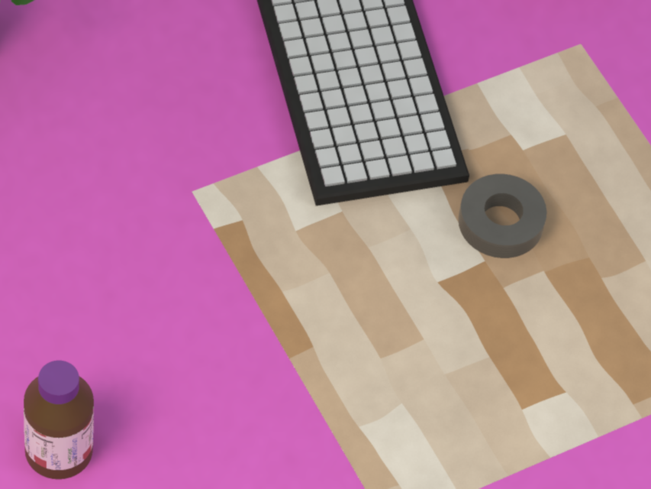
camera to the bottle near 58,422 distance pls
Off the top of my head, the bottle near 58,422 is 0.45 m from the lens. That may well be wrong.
2.09 m.

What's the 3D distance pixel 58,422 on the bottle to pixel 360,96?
0.43 m.

